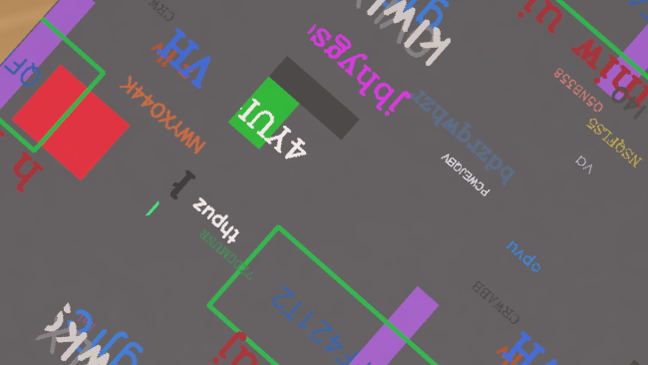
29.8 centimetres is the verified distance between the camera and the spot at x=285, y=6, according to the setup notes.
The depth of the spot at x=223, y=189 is 29.6 centimetres.
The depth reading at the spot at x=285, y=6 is 29.8 centimetres.
